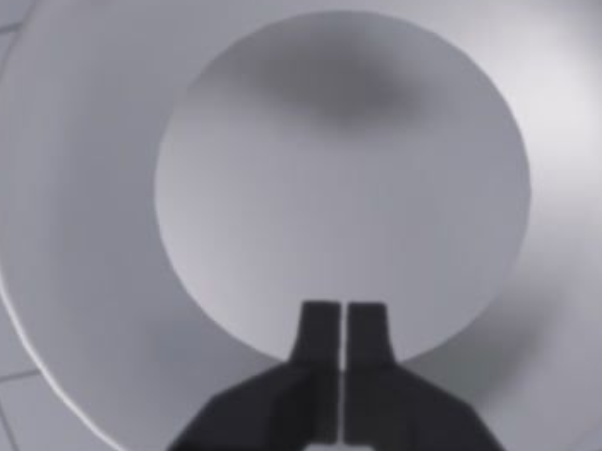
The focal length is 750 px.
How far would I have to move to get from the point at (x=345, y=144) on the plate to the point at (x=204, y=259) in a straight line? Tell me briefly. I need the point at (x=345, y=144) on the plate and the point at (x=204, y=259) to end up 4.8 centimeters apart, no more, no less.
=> Around 5.8 centimeters, point to point.
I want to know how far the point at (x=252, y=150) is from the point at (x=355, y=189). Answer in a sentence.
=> It comes to 3.4 centimeters.
